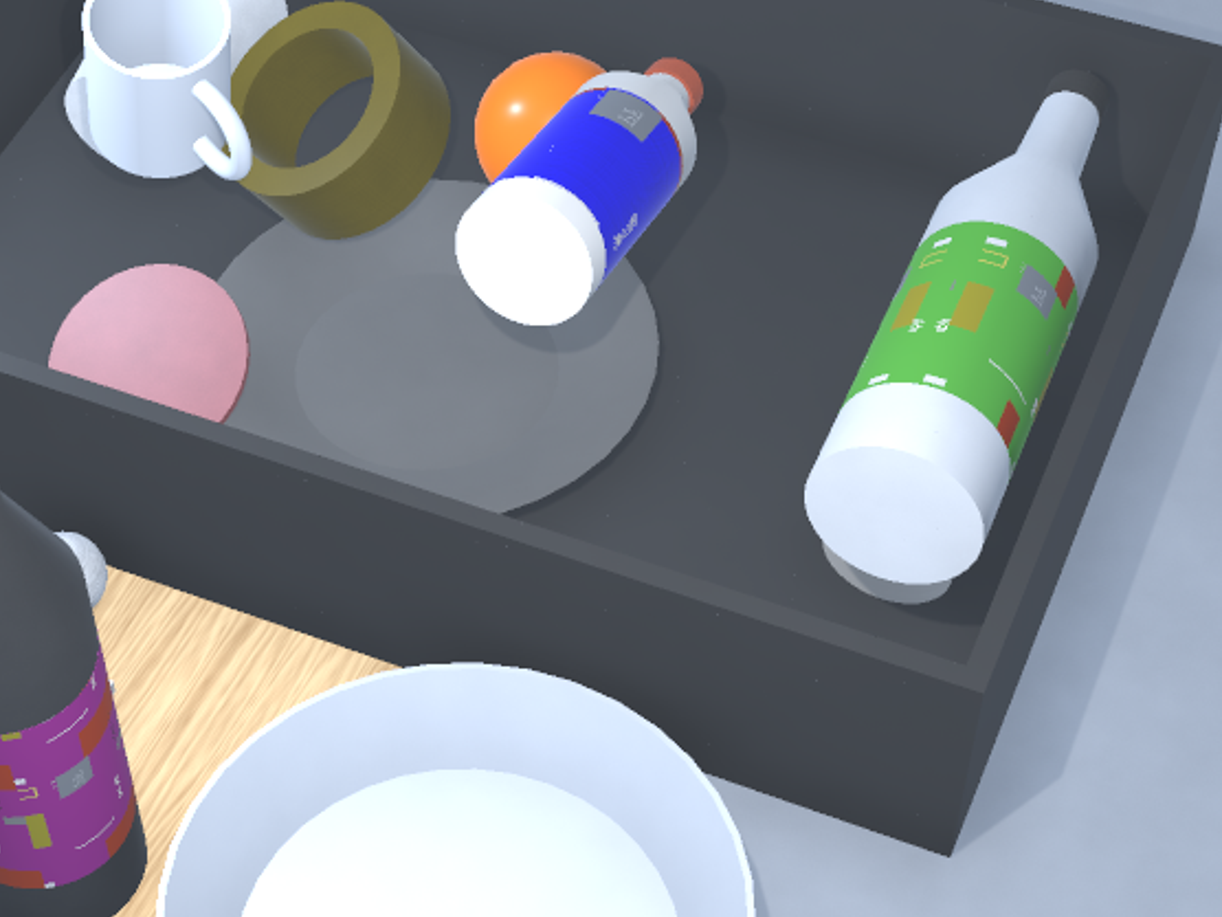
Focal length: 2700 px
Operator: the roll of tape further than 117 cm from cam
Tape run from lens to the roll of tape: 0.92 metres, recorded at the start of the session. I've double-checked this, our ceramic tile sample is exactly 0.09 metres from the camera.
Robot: No
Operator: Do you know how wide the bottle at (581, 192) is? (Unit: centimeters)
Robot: ~4.5 cm
